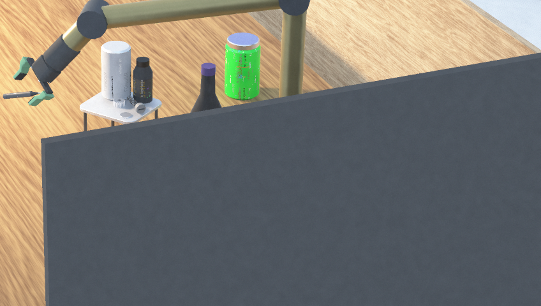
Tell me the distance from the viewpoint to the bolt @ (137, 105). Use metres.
Approximately 3.93 meters.
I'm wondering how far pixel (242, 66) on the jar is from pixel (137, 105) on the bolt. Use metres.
I get 0.37 meters.
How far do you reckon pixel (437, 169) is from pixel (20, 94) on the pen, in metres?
My estimate is 0.83 meters.
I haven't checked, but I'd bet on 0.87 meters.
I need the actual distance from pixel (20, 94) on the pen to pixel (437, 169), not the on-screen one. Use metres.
approx 0.83 meters
